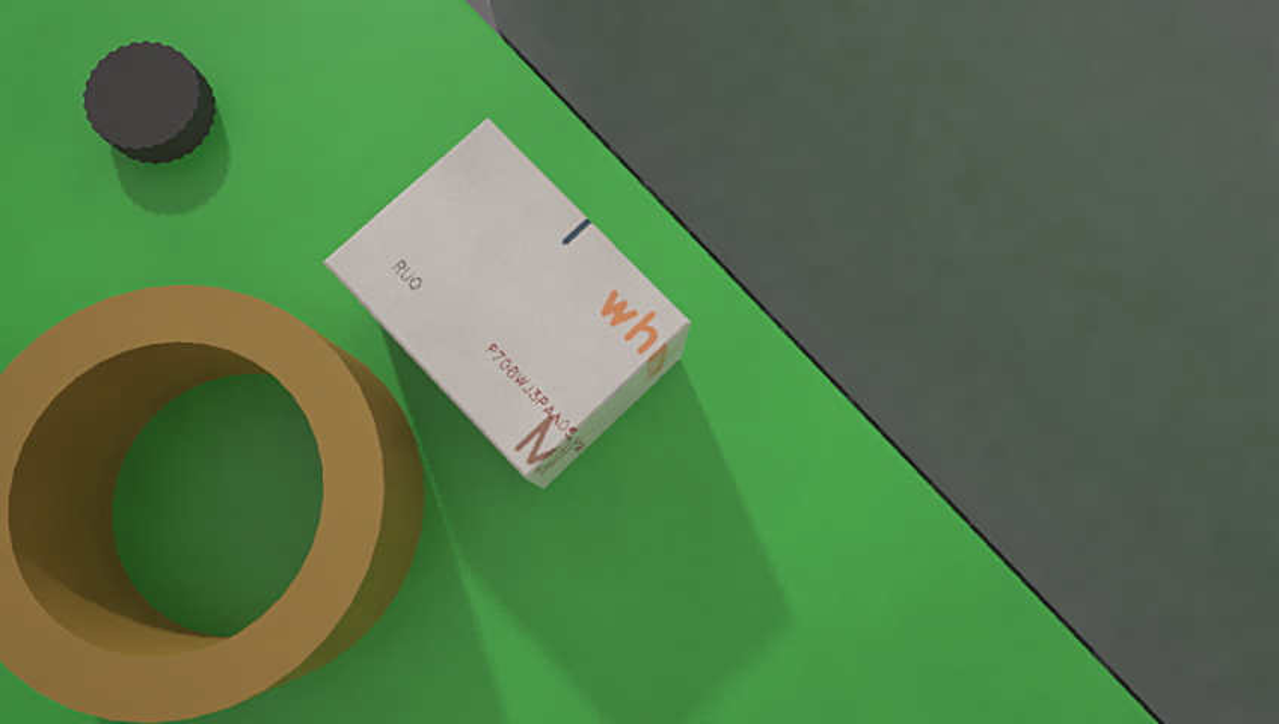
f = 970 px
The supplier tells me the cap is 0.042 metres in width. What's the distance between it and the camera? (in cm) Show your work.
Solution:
True span ≈ 4.2 cm (from the question)
Endpoints: (104, 58), (194, 148)
Span in pixels = √((194 - 104)² + (148 - 58)²) = 127 px
Distance = focal length · true span / span in pixels = 970 · 4.2 / 127 = 32.1 cm
